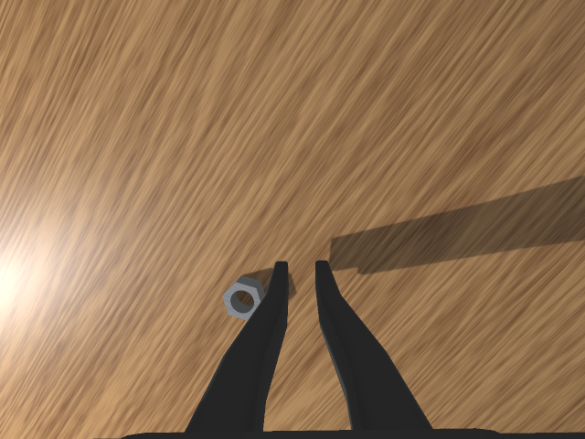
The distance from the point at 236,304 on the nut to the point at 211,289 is 1.4 centimeters.
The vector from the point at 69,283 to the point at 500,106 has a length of 20.6 centimeters.
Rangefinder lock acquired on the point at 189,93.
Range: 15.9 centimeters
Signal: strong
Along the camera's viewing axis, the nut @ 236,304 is 17.1 centimeters out.
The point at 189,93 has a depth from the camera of 15.9 centimeters.
